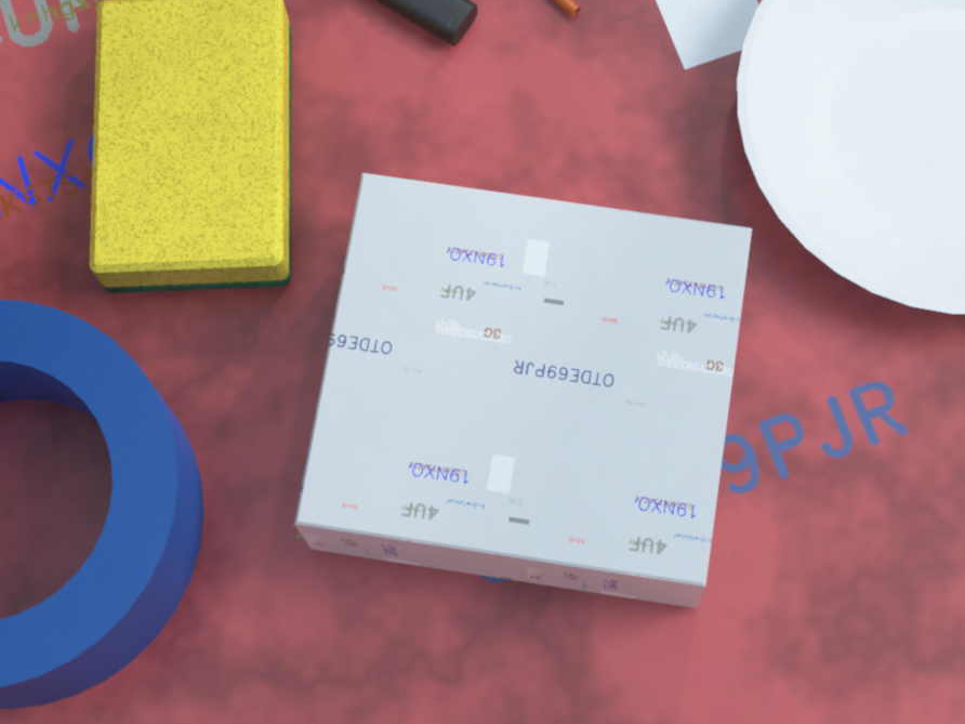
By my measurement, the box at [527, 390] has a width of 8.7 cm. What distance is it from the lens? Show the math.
Real size ~ 8.7 cm (given)
Opposite edges: (326, 361), (725, 418)
Apparent size = sqrt((725 - 326)**2 + (418 - 361)**2) = 403 px
Focal length ~ 2190 px
Depth = focal length * real size / apparent size = 2190 * 8.7 / 403 = 47.3 cm
